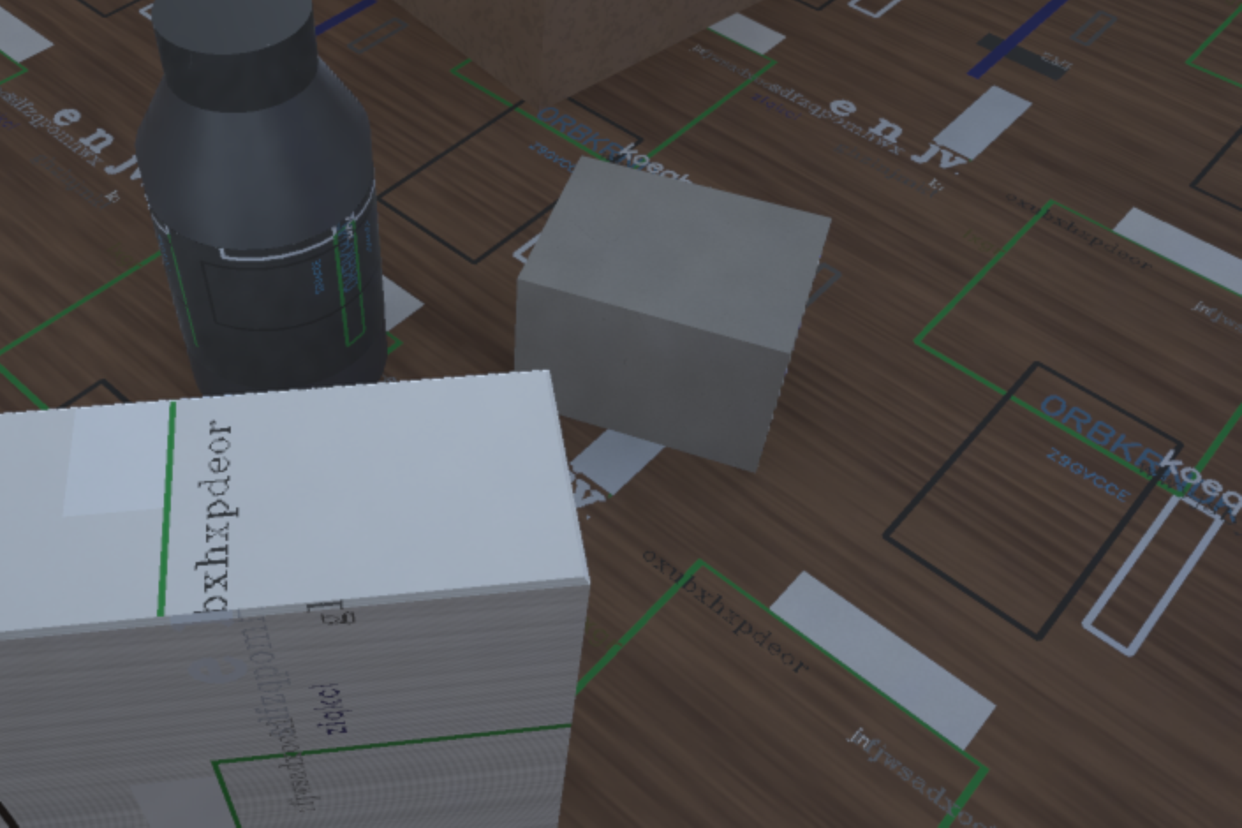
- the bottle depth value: 0.24 m
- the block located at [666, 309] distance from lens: 0.27 m
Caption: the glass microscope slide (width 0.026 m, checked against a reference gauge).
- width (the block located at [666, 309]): 0.06 m
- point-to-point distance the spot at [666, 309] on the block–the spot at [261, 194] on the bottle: 0.09 m
